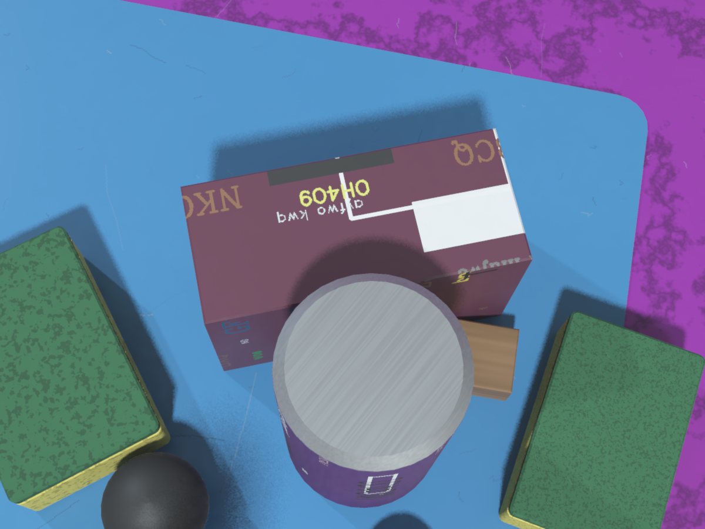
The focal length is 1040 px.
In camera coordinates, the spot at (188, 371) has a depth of 459 mm.
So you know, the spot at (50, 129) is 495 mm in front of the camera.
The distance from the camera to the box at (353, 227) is 398 mm.
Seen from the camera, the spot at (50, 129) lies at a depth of 495 mm.
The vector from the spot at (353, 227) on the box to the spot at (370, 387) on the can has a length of 83 mm.
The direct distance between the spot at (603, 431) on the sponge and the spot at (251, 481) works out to 149 mm.
